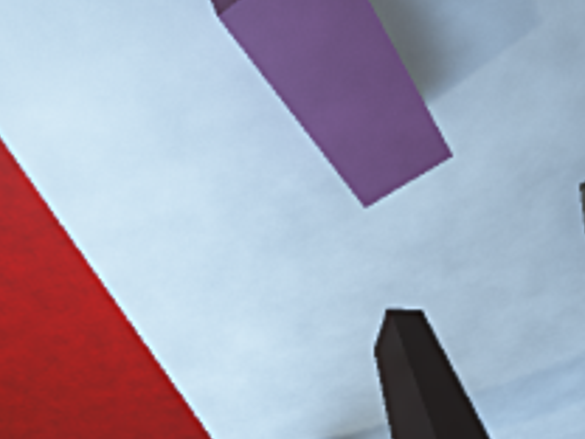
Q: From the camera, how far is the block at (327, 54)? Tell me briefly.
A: Roughly 20.9 centimeters from the viewpoint.
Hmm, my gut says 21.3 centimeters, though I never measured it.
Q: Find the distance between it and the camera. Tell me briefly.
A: Maybe 20.9 centimeters.
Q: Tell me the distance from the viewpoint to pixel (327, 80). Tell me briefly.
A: 21.6 centimeters, roughly.
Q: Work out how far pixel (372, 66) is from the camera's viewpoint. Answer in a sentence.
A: That's 21.8 centimeters.
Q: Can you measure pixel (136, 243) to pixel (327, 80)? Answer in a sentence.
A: I'd say 15.1 centimeters.
